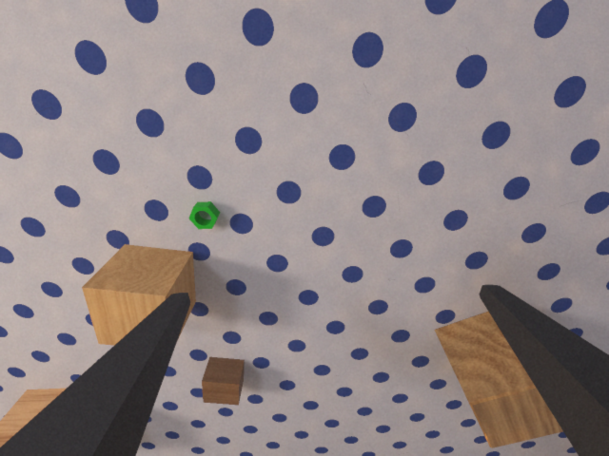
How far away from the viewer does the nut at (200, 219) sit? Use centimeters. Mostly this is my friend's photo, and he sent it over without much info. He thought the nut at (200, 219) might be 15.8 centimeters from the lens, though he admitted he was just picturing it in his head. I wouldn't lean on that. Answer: 19.9
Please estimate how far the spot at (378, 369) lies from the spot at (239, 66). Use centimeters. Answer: 26.8
